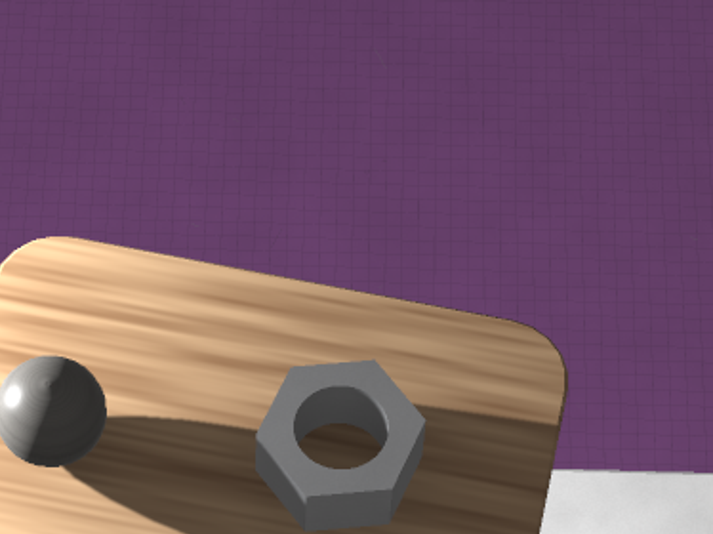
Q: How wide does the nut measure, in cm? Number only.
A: 4.3
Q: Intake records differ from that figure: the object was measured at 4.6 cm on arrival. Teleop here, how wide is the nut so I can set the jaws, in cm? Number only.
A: 4.6
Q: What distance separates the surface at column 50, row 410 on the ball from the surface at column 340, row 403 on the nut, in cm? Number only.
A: 8.3
